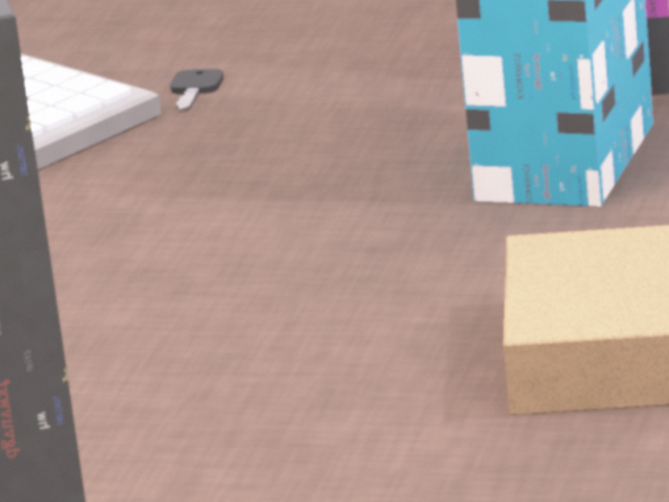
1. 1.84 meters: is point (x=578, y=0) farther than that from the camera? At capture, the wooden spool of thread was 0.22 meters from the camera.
no
